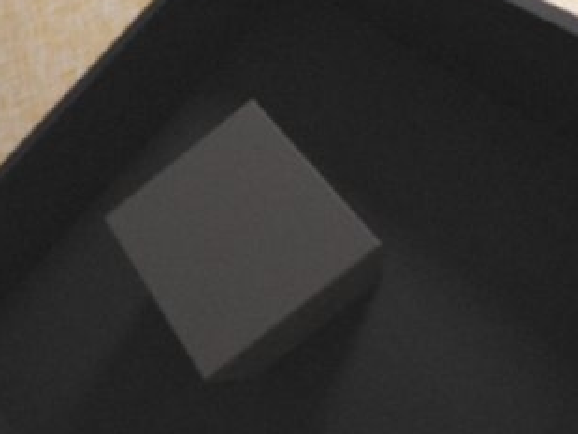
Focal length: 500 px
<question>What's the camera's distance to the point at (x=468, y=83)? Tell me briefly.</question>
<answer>Roughly 20.5 cm.</answer>
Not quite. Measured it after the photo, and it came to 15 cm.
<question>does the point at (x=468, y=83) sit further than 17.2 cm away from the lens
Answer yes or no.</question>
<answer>no</answer>
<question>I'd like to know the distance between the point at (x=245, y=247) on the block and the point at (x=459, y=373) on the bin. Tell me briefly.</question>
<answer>Straight line: 6.6 cm.</answer>
